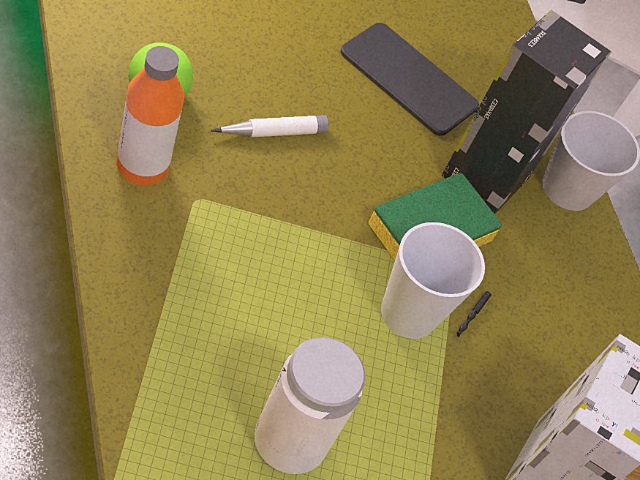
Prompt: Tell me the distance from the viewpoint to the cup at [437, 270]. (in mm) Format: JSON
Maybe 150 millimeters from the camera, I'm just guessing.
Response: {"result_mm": 1096}

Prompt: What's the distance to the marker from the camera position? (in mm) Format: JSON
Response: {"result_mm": 1192}

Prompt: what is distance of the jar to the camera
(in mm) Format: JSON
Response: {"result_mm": 898}

